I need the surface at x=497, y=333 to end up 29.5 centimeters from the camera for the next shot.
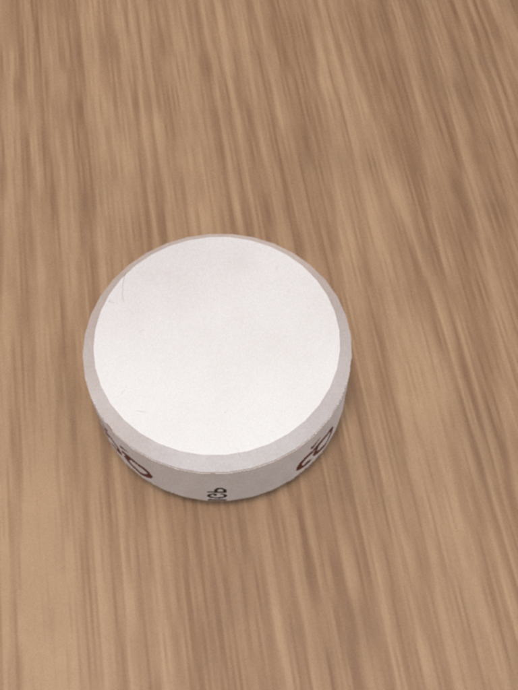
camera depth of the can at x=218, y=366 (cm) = 29.5
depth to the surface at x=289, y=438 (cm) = 28.5
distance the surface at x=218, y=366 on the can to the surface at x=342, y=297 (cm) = 7.1
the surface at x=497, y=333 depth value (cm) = 34
